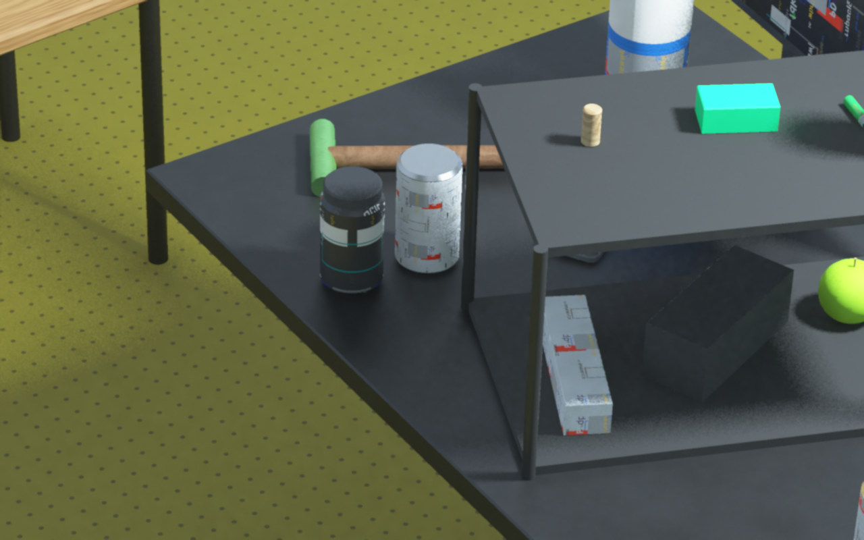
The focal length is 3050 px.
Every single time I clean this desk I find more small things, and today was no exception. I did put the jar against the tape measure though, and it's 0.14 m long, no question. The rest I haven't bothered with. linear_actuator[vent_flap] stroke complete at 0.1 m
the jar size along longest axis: 0.14 m.
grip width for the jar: 0.07 m.
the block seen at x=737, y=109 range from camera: 3.08 m.
